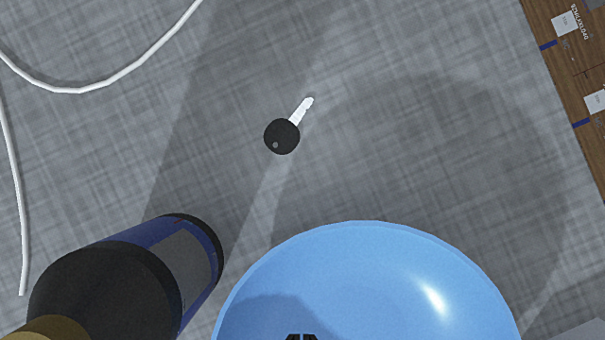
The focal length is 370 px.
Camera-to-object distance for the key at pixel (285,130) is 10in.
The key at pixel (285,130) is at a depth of 10in.
